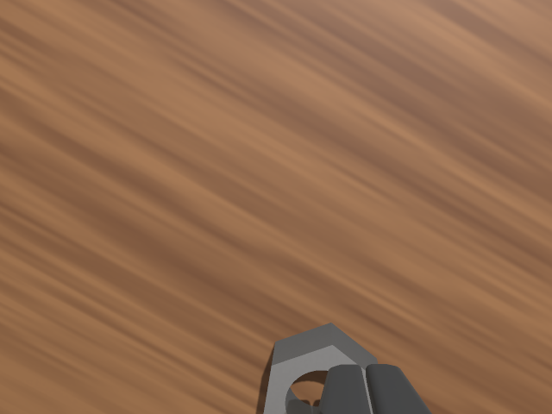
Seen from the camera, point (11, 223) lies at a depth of 0.152 m.
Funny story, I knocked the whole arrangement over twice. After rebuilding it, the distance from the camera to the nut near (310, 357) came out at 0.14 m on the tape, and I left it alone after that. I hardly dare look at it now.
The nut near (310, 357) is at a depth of 0.14 m.
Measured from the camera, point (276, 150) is 0.145 m away.
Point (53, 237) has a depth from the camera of 0.153 m.
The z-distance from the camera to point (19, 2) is 0.142 m.
